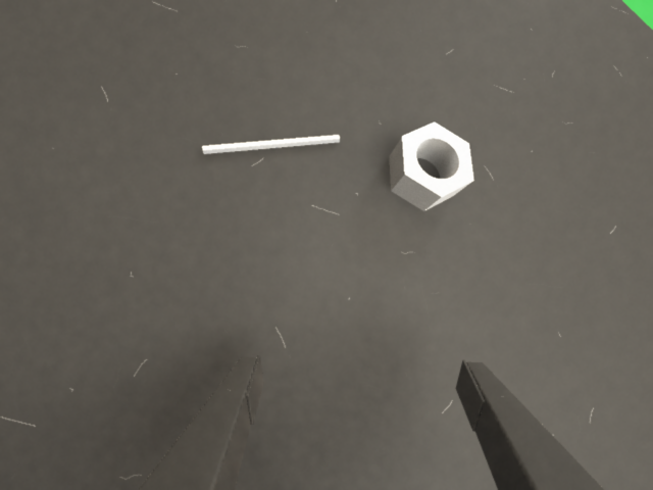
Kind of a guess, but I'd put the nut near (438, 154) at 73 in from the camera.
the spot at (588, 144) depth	8.5 in.
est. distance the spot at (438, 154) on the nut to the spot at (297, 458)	6.7 in.
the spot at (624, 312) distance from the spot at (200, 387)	9.3 in.
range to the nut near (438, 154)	7.2 in.
